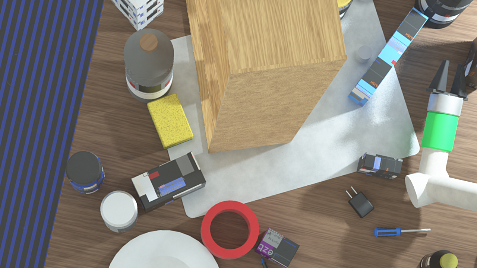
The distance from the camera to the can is 2.18 m.
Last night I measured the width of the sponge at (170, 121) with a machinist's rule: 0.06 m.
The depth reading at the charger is 2.32 m.
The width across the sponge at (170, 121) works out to 0.06 m.
